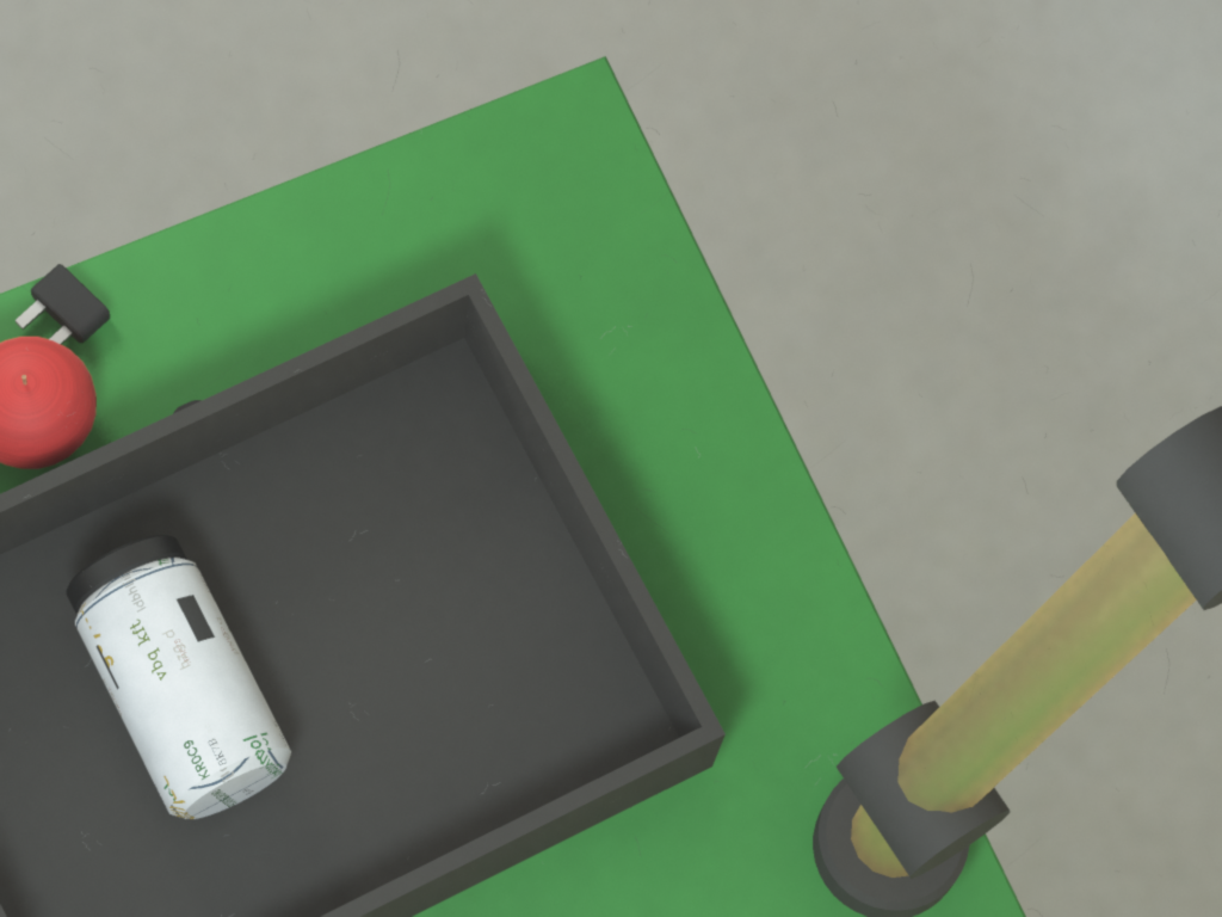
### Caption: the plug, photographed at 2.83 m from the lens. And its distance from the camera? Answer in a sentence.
That's 2.83 m.

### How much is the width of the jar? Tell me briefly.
0.09 m

